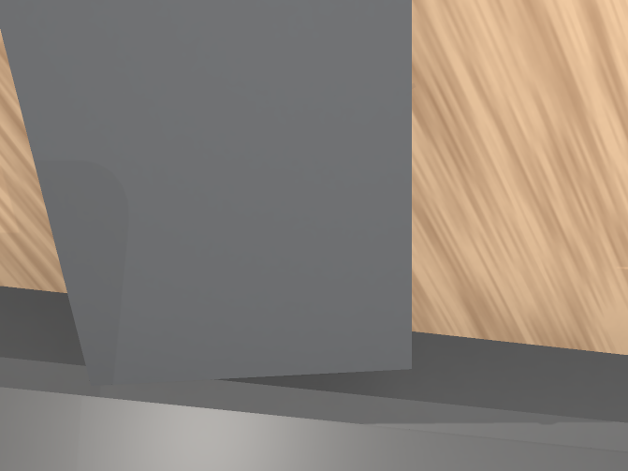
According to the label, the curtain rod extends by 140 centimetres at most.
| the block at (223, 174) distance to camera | 6 centimetres |
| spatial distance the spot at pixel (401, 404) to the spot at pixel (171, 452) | 4 centimetres |
